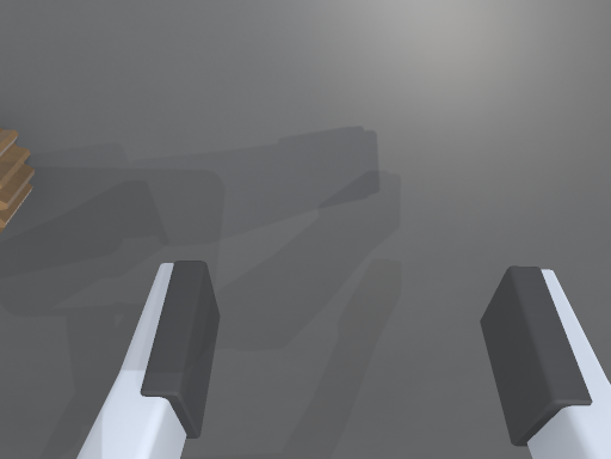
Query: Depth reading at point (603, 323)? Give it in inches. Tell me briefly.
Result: Maybe 8.4 inches.
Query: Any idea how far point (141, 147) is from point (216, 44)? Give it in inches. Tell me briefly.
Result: 1.5 inches or so.
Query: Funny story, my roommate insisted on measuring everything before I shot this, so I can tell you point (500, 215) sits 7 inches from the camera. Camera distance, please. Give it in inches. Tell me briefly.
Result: 7 inches.
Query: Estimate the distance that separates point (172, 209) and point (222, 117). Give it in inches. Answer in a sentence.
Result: I get 1.5 inches.
